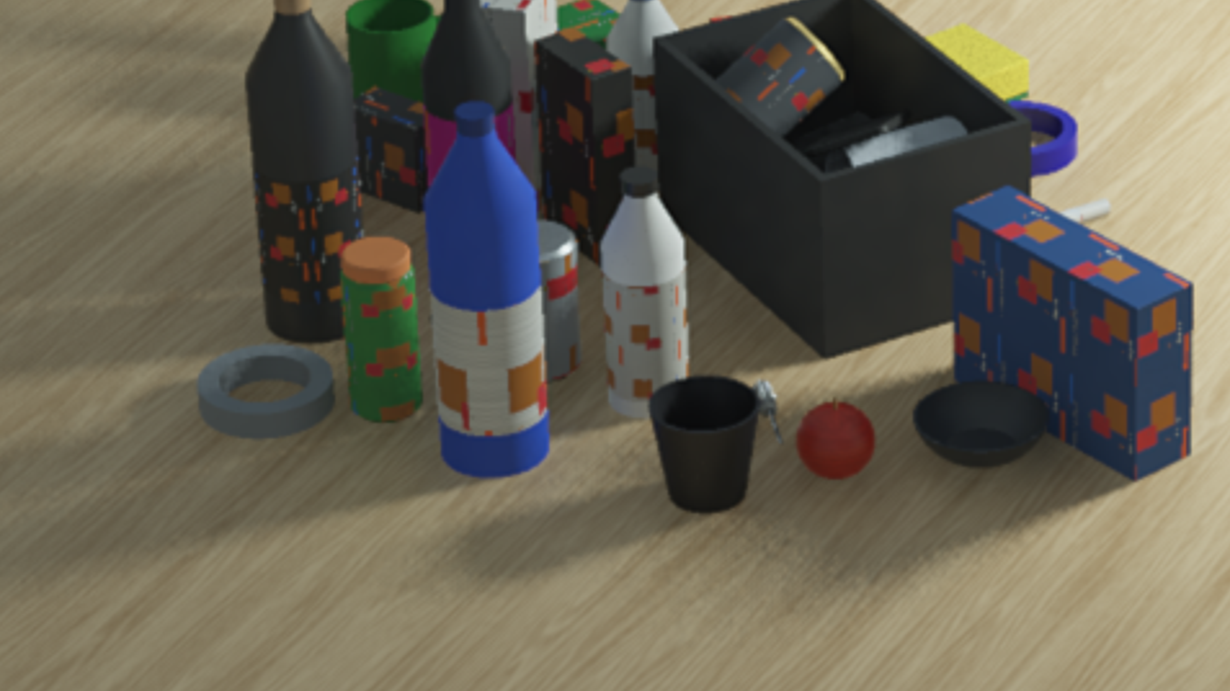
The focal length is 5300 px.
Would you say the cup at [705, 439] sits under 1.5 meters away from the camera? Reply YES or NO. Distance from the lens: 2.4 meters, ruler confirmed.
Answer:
NO
